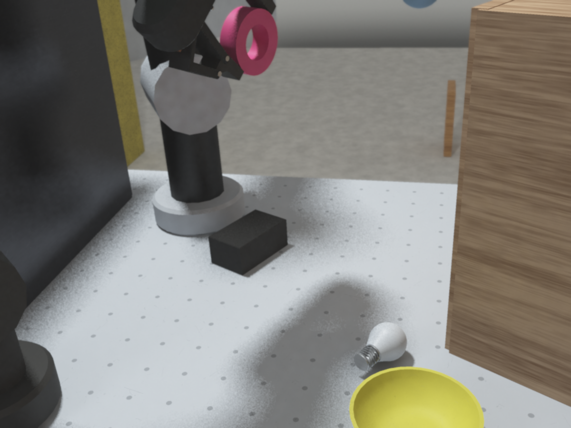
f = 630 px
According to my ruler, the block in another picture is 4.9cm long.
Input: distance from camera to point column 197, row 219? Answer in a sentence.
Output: I'd say 77.1cm.
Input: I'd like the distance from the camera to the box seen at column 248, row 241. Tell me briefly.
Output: Looks like 69.2cm.
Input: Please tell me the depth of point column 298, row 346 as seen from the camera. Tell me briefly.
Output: Looks like 58.5cm.
